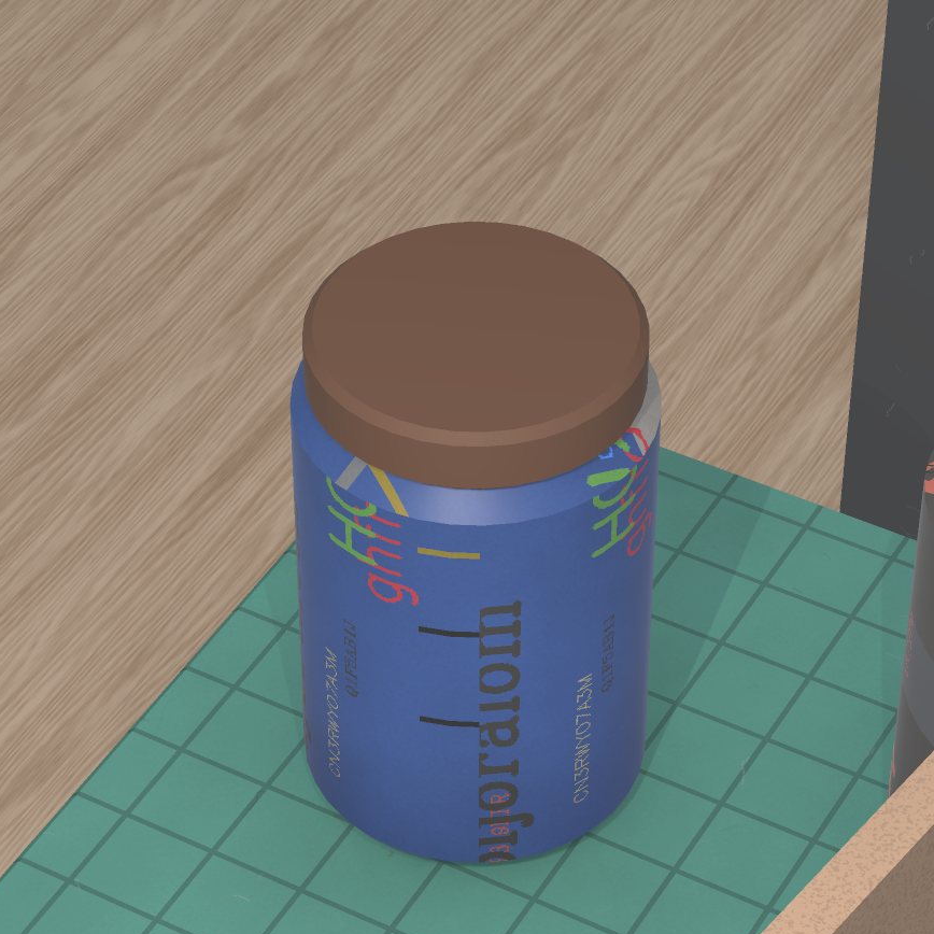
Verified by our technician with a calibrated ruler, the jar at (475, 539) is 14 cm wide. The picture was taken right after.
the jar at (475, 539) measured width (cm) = 14
